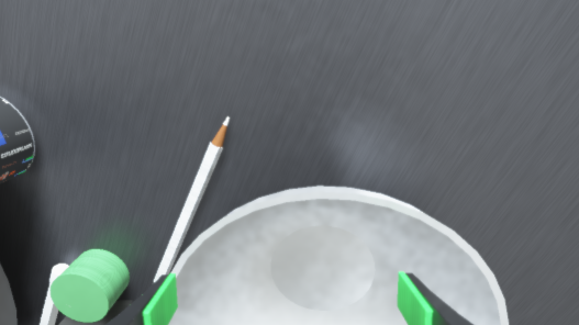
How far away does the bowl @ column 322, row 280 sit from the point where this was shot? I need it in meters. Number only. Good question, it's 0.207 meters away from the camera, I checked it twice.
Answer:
0.207
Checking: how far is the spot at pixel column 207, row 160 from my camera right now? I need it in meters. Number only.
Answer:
0.18
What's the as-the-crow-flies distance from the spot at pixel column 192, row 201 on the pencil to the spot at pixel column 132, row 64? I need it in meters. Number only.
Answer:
0.082
